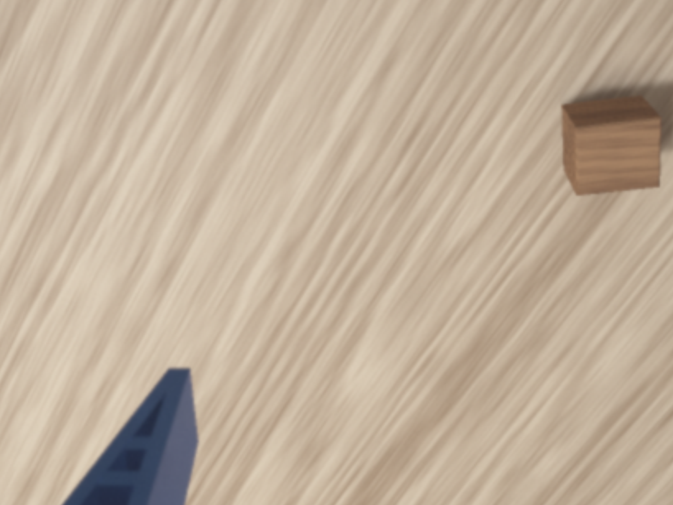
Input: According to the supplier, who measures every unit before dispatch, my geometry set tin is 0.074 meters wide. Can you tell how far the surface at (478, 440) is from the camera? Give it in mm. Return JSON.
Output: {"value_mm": 477}
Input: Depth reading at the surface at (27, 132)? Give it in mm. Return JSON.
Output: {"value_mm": 409}
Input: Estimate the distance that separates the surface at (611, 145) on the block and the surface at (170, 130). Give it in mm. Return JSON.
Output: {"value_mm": 195}
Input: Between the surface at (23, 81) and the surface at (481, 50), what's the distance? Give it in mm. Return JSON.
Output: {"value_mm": 204}
